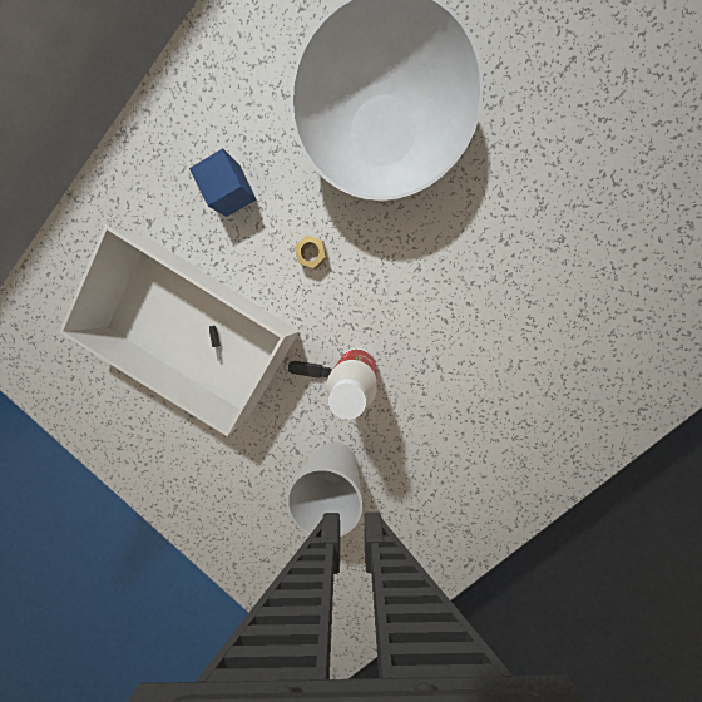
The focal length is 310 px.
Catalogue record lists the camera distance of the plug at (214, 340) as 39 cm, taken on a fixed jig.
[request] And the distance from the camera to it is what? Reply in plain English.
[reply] The answer is 39 cm.
